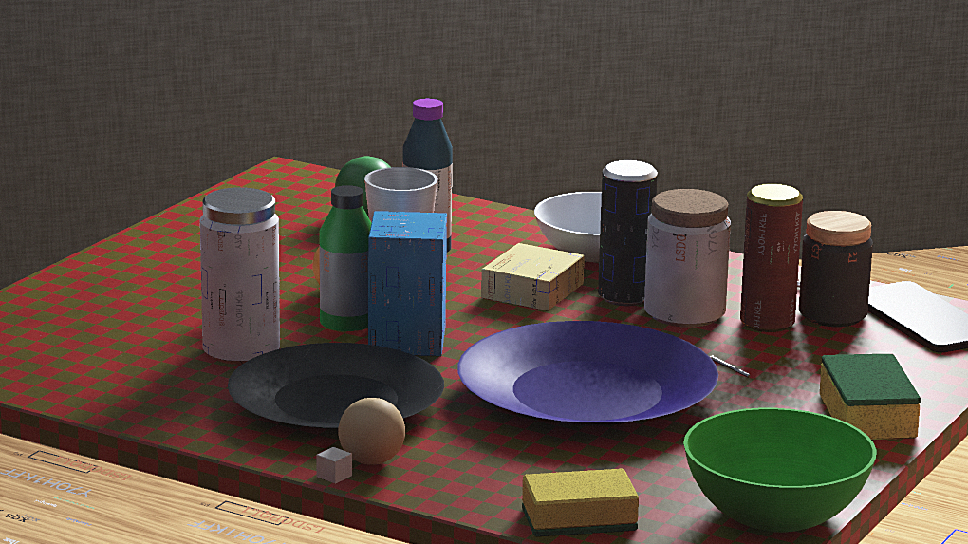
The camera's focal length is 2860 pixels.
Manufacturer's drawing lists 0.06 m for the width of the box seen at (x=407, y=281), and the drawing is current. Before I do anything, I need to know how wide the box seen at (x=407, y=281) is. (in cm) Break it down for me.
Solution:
Real size ≈ 6.0 cm (from the question)
Answer: 6.0 cm
